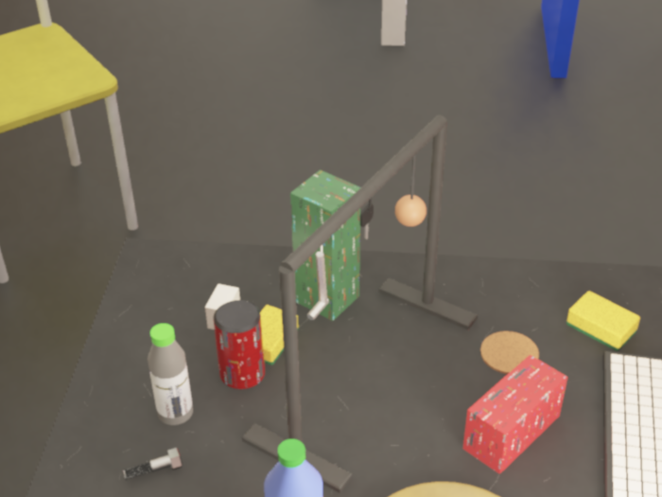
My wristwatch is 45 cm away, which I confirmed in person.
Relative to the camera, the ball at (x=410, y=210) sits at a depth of 137 cm.
